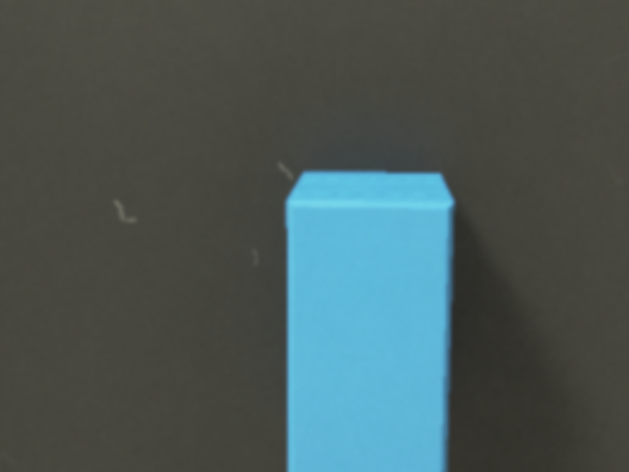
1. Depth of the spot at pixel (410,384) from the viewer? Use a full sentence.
The depth of the spot at pixel (410,384) is 17.5 cm.
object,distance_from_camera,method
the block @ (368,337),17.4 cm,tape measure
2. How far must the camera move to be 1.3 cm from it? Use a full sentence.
That comes to 16.1 cm.
